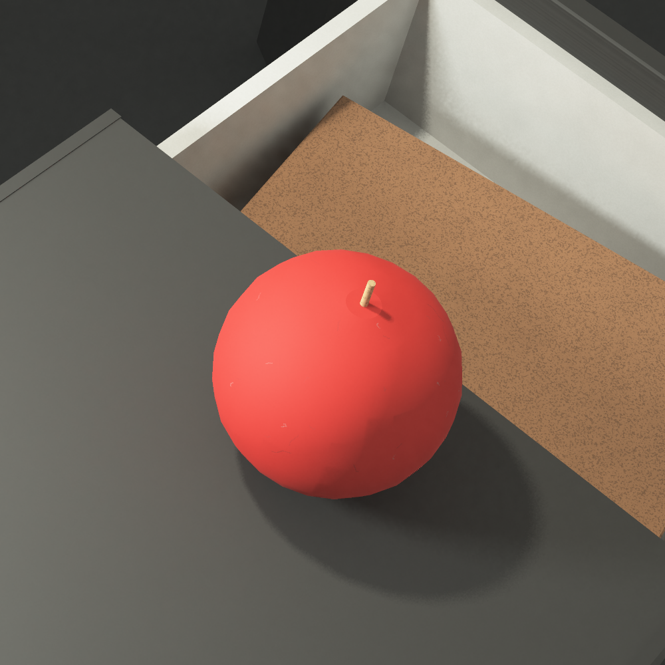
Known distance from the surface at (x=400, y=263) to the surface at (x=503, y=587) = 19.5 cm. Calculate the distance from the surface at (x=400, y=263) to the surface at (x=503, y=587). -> 19.5 cm
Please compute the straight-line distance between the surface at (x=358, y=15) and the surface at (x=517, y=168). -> 11 cm
